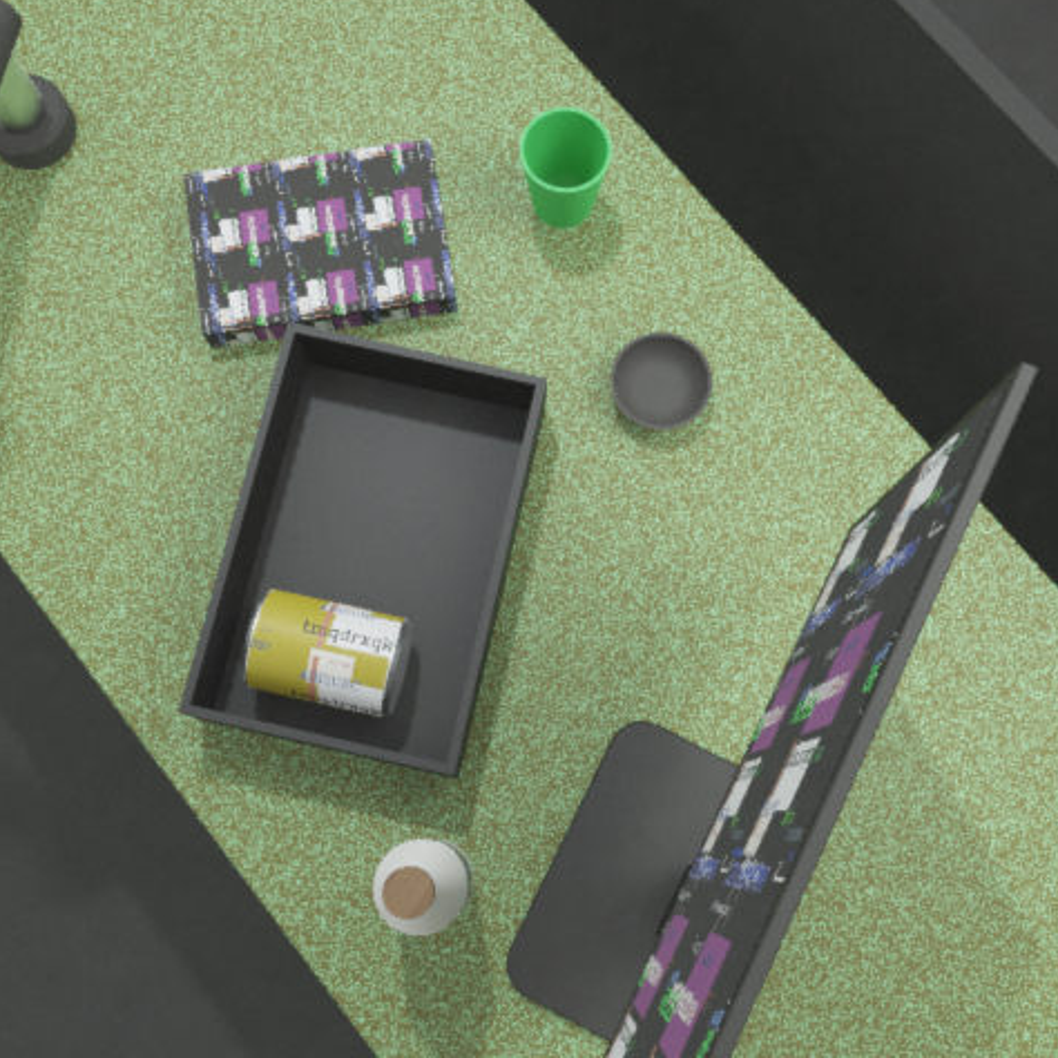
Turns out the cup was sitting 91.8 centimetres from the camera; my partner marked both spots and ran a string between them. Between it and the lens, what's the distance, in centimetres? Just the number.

91.8

